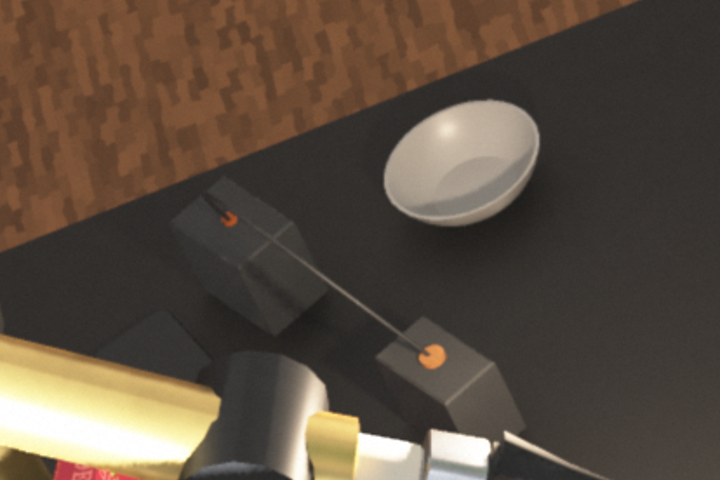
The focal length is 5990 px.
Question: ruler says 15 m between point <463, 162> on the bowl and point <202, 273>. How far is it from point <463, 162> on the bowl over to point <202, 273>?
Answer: That 15 m doesn't fit this picture. I'd estimate 0.24 m.

